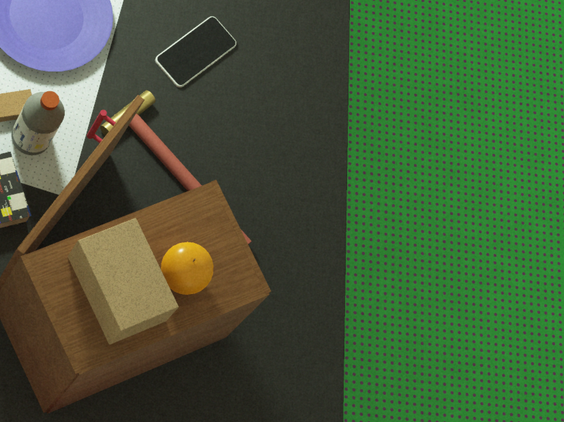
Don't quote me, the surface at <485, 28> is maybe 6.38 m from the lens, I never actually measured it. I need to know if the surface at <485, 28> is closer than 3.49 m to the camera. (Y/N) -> N.
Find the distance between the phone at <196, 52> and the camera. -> About 3.68 m.
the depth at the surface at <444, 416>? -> About 4.34 m.
